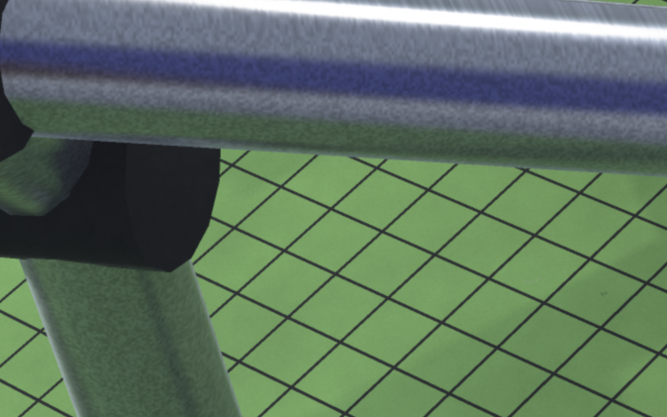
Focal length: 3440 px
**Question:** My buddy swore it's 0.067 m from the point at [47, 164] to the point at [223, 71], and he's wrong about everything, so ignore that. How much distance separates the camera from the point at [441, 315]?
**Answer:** 1.017 m

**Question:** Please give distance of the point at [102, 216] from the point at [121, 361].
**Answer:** 0.057 m

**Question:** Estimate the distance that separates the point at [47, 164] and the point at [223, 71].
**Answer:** 0.058 m

